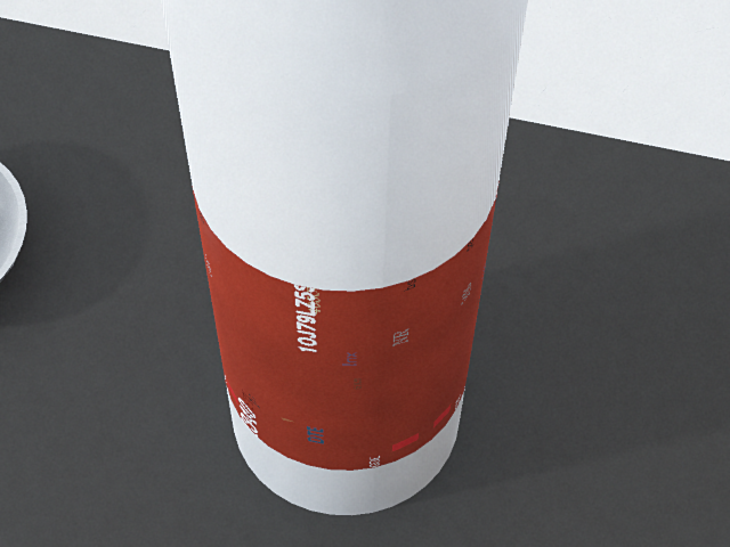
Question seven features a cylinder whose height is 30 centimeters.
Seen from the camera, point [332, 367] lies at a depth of 37.5 centimeters.
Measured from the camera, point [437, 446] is 45.4 centimeters away.
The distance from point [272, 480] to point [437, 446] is 6.2 centimeters.
